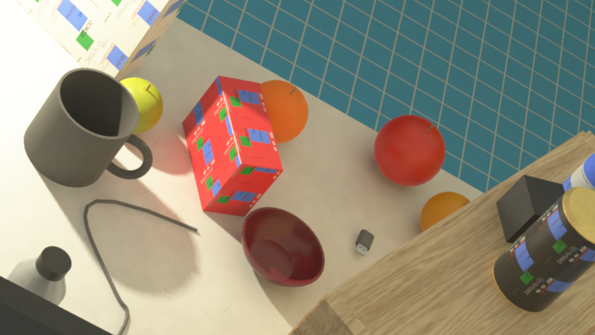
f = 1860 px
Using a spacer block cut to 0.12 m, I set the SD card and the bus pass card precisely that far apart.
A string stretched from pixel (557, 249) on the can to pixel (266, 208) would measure 0.41 m.
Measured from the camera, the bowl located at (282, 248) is 2.01 m away.
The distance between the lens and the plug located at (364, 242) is 2.08 m.
